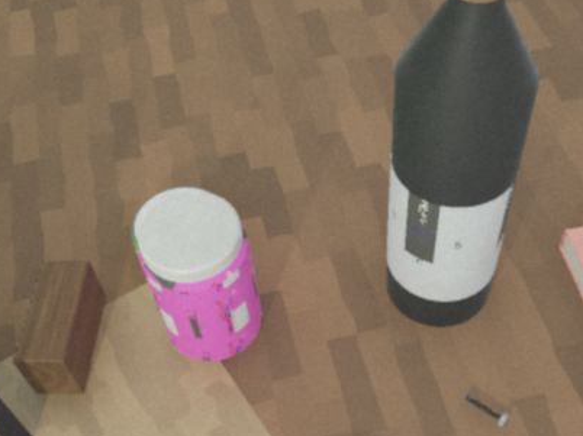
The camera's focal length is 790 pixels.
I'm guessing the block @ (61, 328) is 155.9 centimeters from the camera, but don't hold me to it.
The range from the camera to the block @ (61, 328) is 59.5 centimeters.
